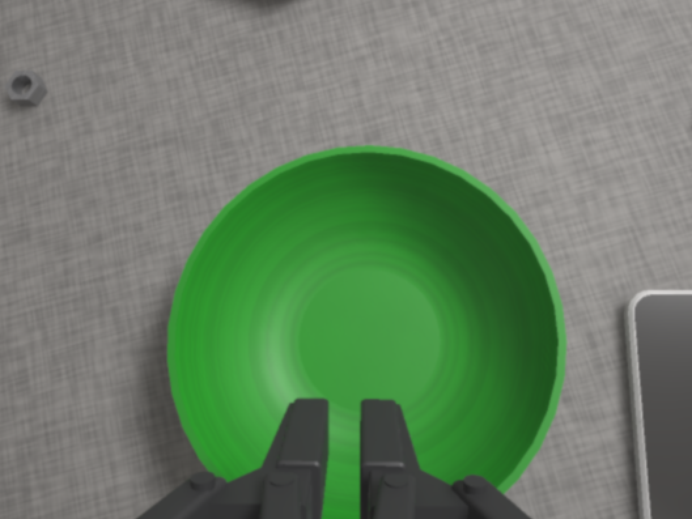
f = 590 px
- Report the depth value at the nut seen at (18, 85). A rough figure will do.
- 31 cm.
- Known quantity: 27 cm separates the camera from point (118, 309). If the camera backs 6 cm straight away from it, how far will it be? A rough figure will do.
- 33 cm.
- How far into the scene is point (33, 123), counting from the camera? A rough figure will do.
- 29 cm.
